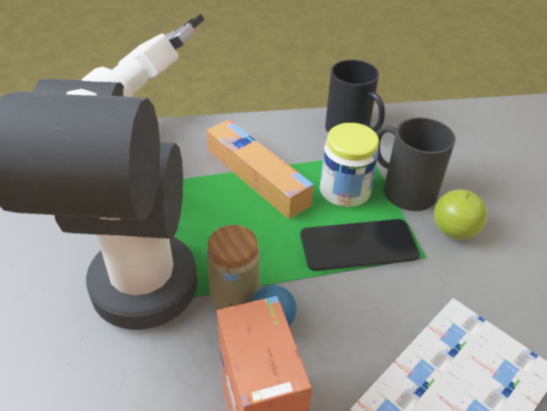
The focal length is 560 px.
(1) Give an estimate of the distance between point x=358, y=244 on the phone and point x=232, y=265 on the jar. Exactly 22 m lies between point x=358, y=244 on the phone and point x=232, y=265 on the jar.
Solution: About 21.7 centimetres, going by the photo. Is 22 m a typo?
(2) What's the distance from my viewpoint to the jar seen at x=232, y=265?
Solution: About 62.2 centimetres.
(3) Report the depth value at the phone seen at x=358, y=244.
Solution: About 76.5 centimetres.
